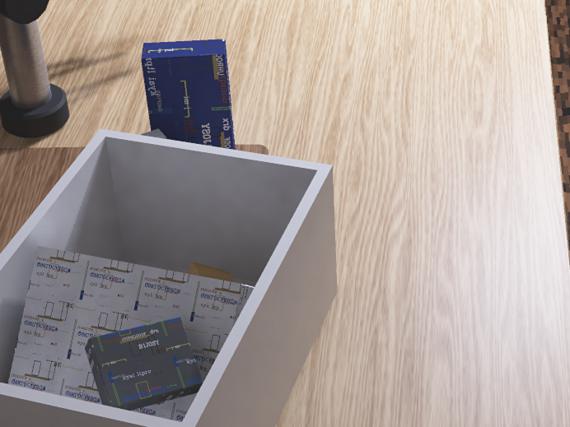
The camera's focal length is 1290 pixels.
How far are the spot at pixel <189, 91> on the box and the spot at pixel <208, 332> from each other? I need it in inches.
16.2 inches
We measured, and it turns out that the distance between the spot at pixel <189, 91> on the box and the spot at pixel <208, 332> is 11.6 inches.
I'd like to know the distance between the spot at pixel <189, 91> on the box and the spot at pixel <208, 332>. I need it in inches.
11.6 inches
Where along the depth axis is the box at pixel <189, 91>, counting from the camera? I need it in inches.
42.4 inches
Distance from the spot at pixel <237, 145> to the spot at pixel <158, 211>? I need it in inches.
7.3 inches
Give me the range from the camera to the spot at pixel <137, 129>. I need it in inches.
47.6 inches
